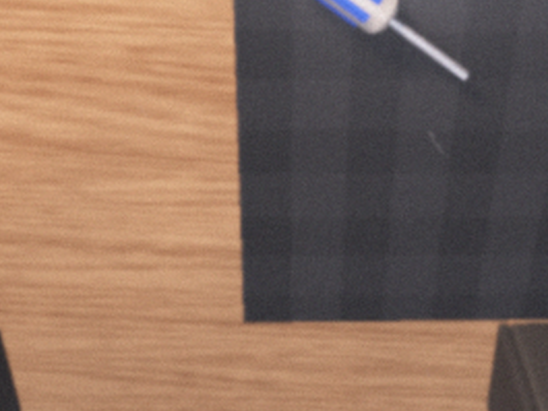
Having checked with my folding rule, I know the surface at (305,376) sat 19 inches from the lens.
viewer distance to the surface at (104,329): 18.2 inches
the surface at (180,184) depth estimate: 15.9 inches
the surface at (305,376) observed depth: 19 inches
